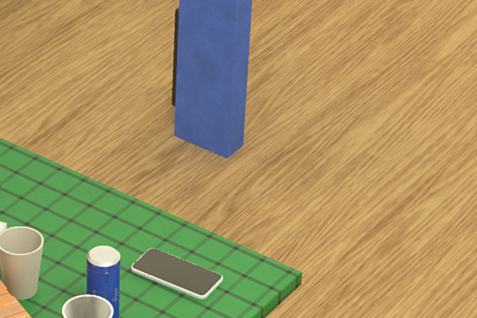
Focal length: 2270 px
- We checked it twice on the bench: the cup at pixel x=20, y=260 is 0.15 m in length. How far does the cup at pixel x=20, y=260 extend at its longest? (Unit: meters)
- 0.15 m.
